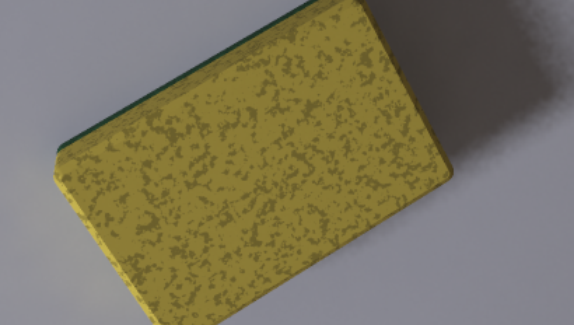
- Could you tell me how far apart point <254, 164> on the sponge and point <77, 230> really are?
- 6.1 centimetres
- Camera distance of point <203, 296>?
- 27.5 centimetres
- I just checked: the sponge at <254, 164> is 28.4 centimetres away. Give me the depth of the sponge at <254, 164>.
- 28.4 centimetres
